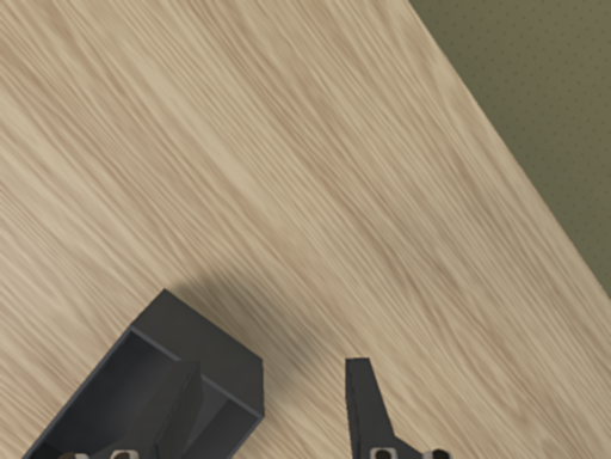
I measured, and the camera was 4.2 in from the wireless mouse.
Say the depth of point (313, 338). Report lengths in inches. 11.4 in
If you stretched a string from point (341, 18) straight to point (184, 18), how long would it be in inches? 4.3 in
